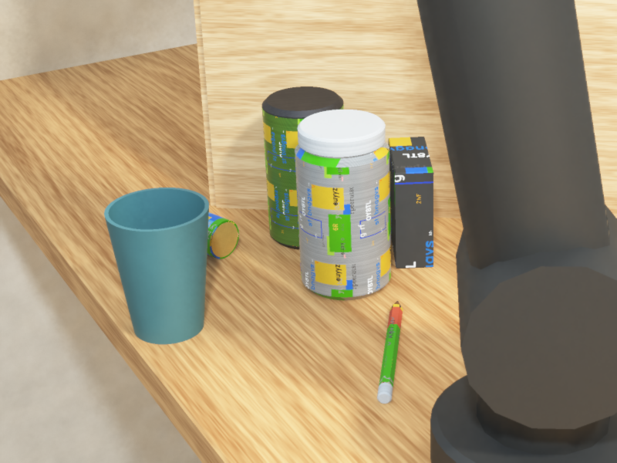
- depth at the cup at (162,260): 34 inches
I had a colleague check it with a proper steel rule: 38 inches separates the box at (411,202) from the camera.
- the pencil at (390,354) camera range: 33.8 inches
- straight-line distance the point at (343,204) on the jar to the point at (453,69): 11.6 inches
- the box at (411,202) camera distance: 38 inches
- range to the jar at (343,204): 35.7 inches
